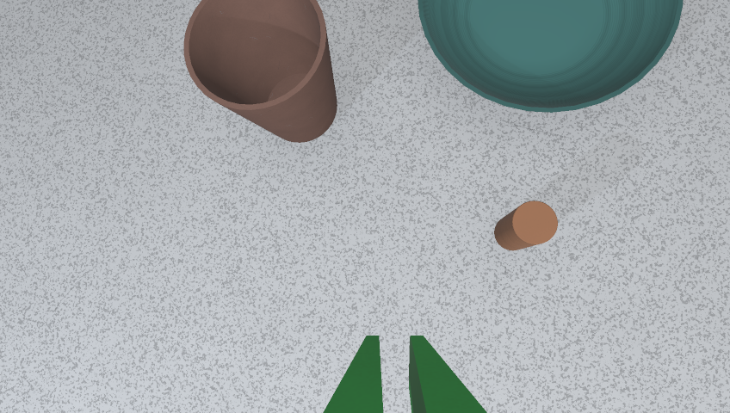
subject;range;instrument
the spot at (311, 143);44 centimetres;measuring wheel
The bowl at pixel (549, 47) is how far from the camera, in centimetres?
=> 42.2
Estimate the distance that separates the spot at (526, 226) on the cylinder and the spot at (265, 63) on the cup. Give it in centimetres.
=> 26.2
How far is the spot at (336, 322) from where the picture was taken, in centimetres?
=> 41.3
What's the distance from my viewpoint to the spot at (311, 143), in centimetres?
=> 44
